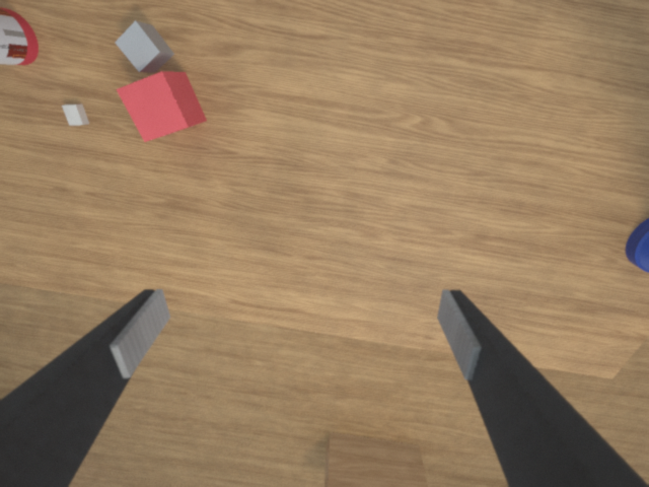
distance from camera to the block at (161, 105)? ~342 mm
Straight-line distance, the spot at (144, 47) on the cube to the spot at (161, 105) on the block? ~62 mm
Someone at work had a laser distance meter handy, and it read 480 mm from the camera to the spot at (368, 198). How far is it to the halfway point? 240 mm
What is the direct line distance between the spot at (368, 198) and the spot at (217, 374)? ~1902 mm
